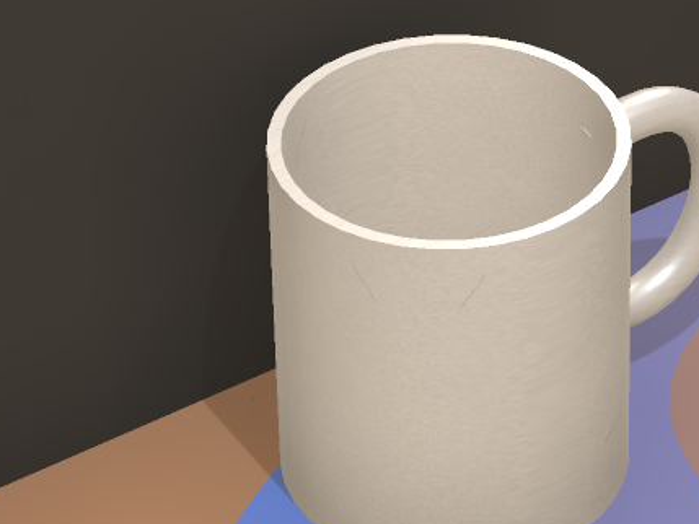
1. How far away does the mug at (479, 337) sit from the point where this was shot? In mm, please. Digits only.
1076
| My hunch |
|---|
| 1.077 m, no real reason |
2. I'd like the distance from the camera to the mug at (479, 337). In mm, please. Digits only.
1076
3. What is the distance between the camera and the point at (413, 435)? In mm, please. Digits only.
1093
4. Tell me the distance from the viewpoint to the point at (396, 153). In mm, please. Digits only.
1136
